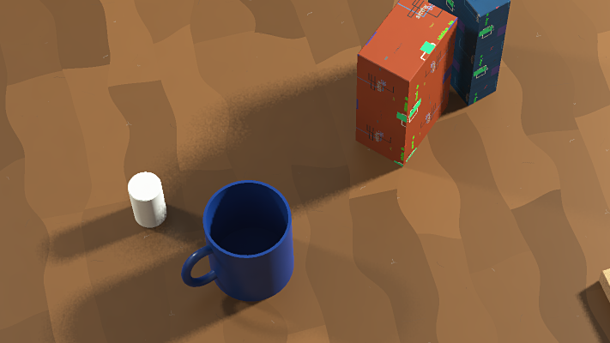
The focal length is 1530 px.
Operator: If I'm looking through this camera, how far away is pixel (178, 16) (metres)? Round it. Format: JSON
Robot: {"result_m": 1.8}
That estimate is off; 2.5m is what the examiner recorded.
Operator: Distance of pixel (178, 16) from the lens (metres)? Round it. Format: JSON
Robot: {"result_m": 2.5}
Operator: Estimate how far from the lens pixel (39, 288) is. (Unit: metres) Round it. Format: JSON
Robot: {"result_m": 2.3}
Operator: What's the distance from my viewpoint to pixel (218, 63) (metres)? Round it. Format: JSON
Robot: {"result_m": 2.5}
